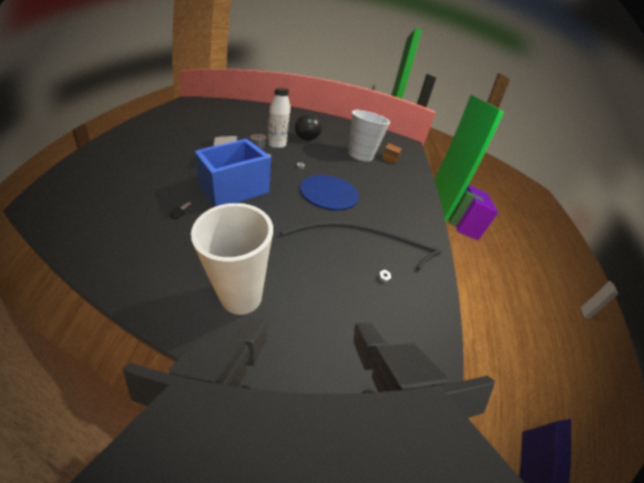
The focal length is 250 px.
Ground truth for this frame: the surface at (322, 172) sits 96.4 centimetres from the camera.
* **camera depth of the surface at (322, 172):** 96.4 centimetres.
